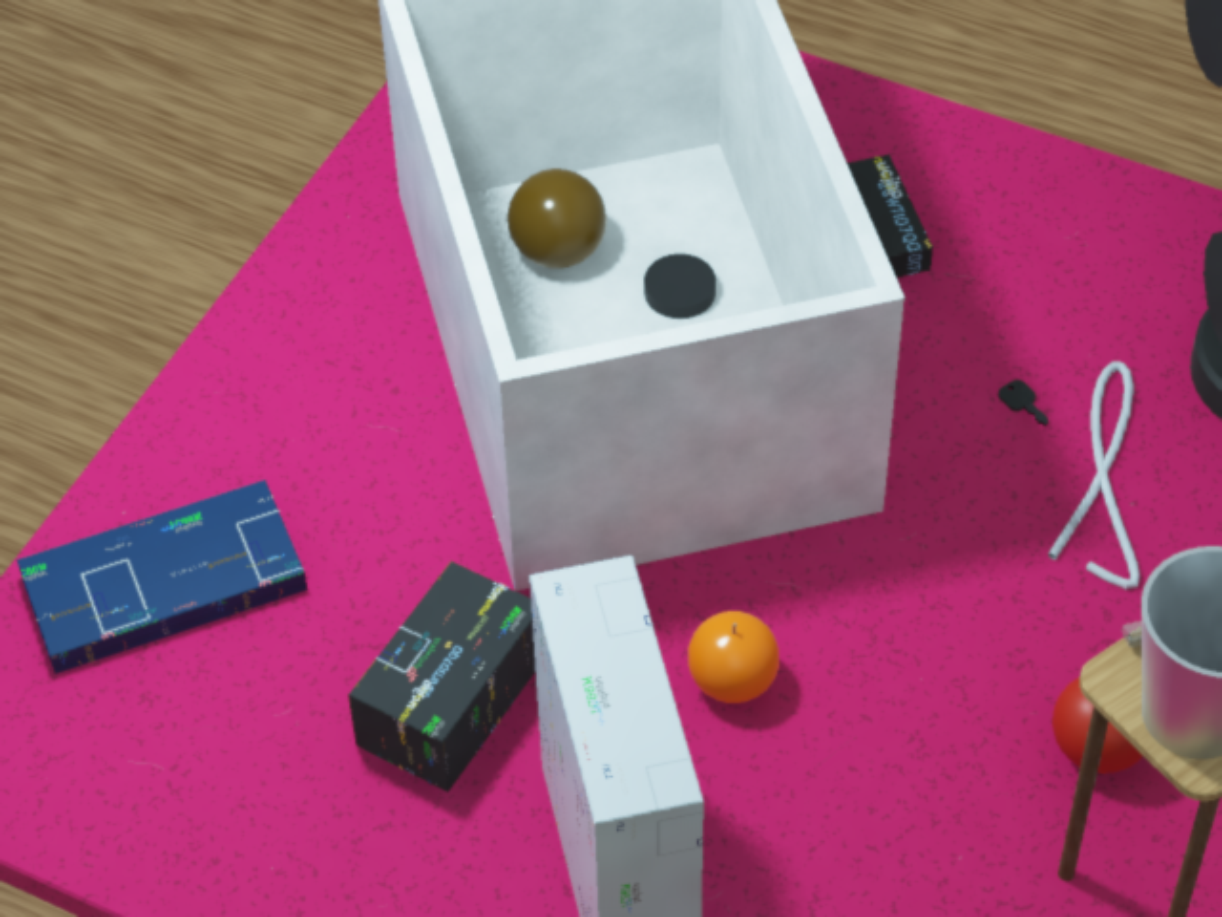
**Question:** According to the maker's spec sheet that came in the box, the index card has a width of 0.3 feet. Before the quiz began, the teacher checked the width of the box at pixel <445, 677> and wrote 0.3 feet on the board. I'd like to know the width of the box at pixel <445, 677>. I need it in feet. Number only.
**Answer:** 0.3

